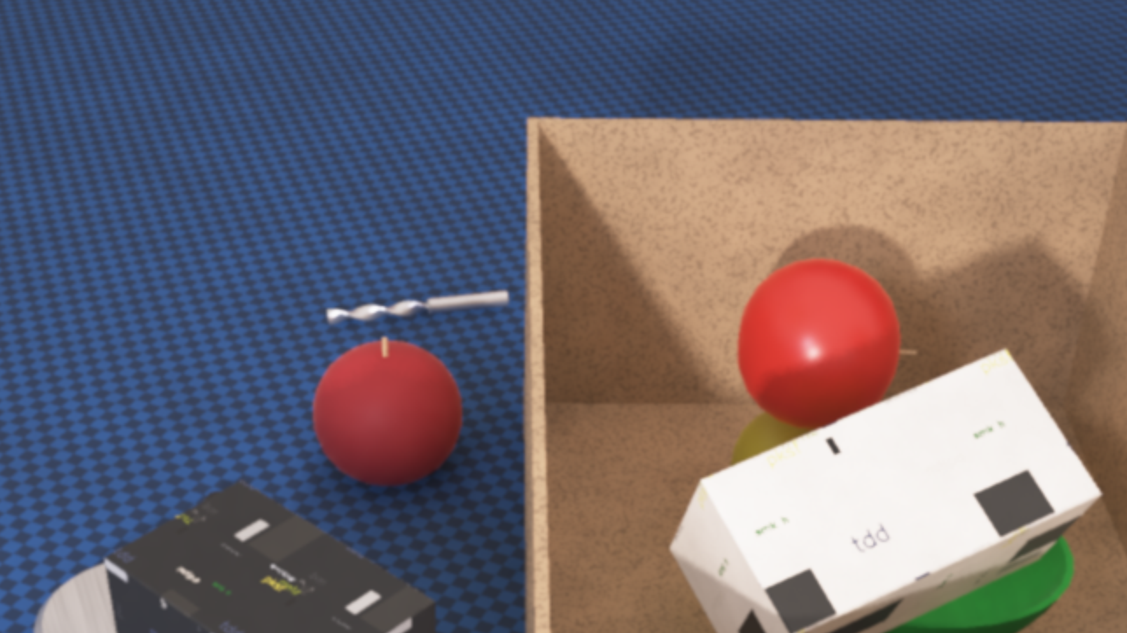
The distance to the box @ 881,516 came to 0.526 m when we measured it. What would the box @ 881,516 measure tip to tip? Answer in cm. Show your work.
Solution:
Distance = 52.6 cm (as stated)
Endpoints: (698, 600), (1059, 430)
Apparent span = √((1059 − 698)² + (600 − 430)²) = 399 px
Focal length ≈ 1820 px
Actual span = distance × apparent span / focal length = 52.6 × 399 / 1820 = 11.5 cm
